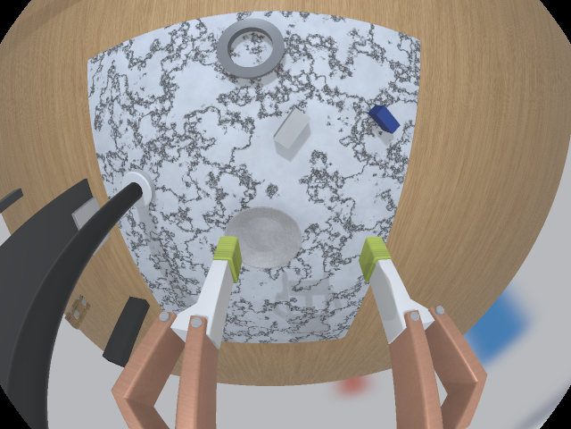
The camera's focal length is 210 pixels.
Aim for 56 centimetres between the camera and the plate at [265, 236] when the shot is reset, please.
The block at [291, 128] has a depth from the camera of 32 centimetres.
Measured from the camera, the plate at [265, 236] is 47 centimetres away.
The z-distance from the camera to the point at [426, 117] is 88 centimetres.
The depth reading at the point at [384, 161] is 39 centimetres.
